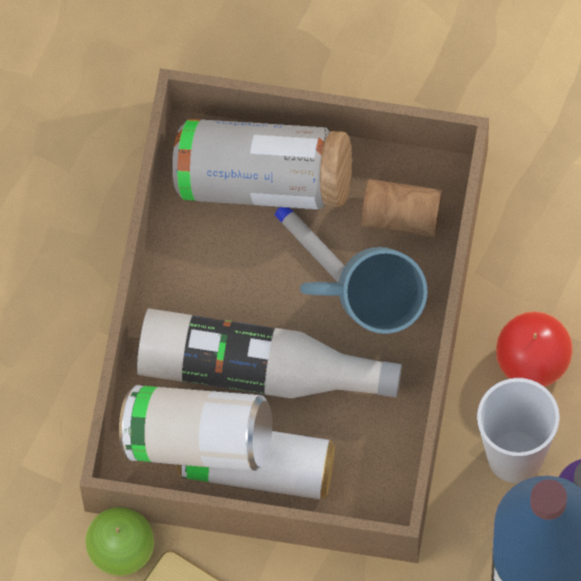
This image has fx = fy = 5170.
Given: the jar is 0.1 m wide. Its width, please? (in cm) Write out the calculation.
Real span = 10.0 cm (given)
Answer: 10.0 cm
